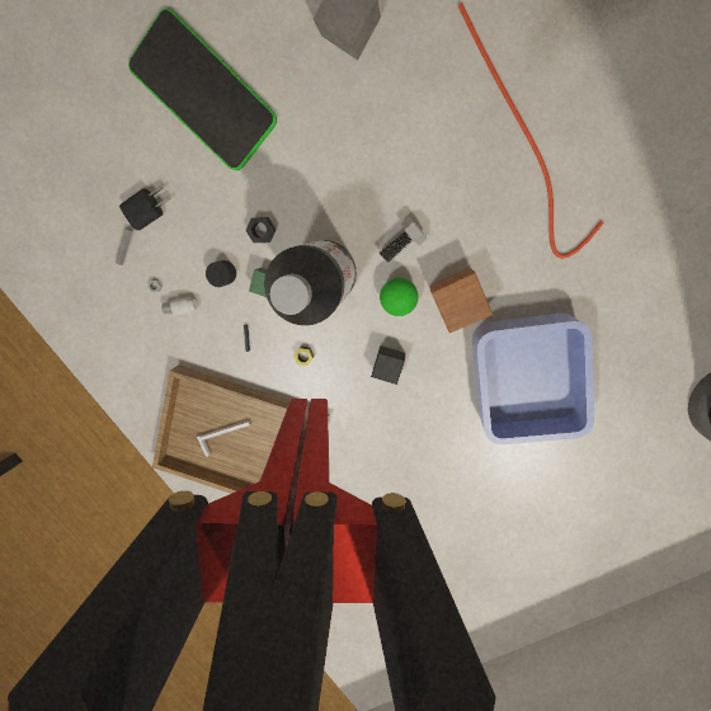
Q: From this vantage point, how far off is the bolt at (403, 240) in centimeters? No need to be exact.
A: approximately 47 cm
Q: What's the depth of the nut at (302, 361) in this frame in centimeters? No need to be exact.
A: approximately 53 cm
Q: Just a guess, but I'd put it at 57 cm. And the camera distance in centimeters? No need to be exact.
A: approximately 53 cm
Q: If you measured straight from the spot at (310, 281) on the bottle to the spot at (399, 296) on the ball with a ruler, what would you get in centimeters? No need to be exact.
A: approximately 12 cm
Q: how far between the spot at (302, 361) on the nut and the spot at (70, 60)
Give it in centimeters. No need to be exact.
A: approximately 39 cm
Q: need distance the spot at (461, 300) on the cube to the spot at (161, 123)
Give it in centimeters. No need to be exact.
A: approximately 35 cm
